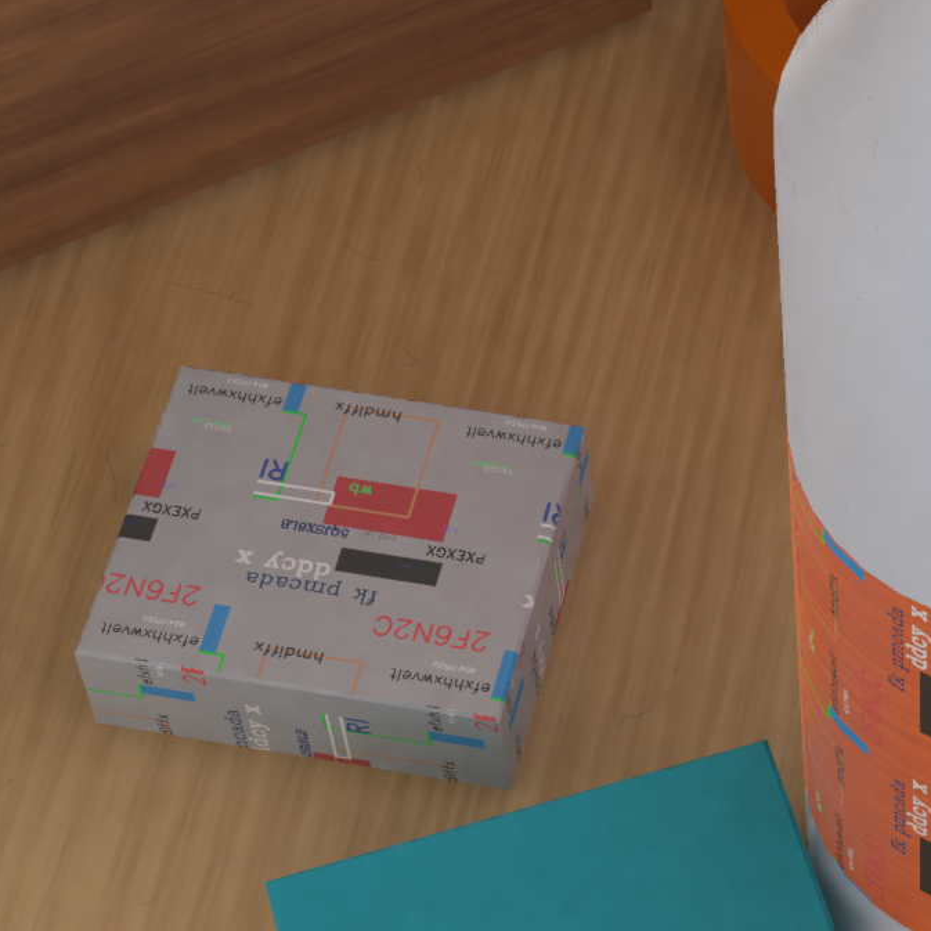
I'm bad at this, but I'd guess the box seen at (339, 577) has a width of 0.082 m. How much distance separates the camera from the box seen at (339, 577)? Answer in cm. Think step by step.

Physical size ≈ 9.3 cm
Opposite edges: (117, 538), (561, 610)
Size in pixels = √((561 - 117)² + (610 - 538)²) = 450 px
Focal length ≈ 3920 px
Distance = focal length × physical size / size in pixels = 3920 × 9.3 / 450 = 81.0 cm
